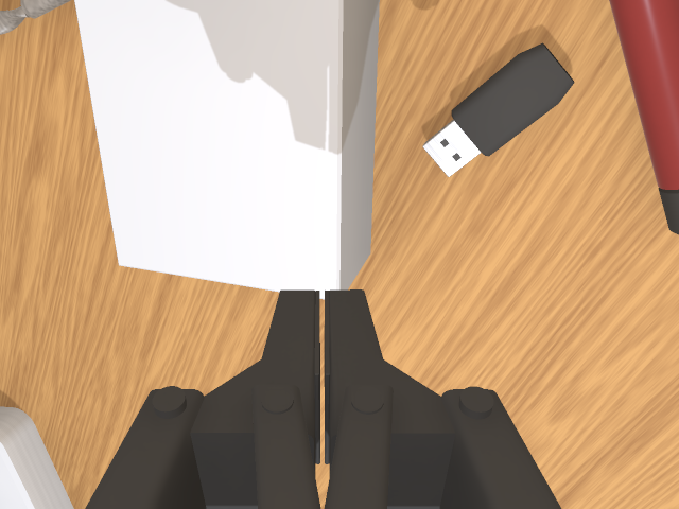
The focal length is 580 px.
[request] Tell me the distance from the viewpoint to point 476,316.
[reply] I'd say 19.3 centimetres.
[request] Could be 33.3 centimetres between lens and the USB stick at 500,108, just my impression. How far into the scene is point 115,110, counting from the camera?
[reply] About 16.1 centimetres.
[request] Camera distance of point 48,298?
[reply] It's about 25.2 centimetres away.
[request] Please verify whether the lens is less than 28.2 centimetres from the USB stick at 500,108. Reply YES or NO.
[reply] YES
